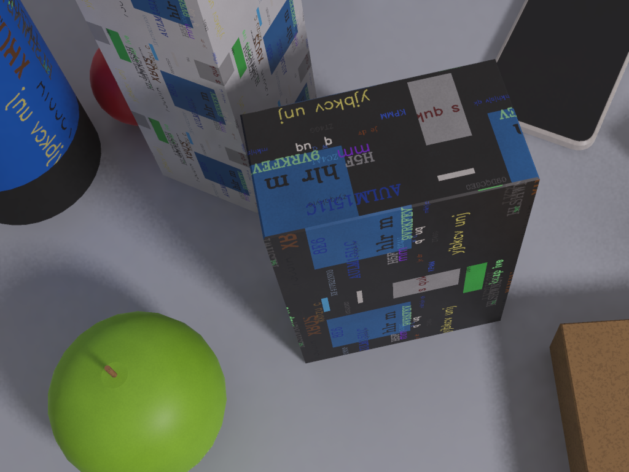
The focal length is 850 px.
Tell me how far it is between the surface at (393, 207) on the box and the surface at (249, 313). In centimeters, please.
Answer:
17.1 cm
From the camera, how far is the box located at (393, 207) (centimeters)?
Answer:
Depth: 31.6 cm.
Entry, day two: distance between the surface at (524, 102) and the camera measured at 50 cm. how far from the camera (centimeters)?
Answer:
No need to estimate: it's 50 cm.
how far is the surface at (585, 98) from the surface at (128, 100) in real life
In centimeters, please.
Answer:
Straight line: 26.1 cm.
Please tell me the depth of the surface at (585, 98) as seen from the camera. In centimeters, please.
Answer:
49.7 cm from the camera.
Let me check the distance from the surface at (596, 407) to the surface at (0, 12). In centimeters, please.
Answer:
I get 32.9 cm.
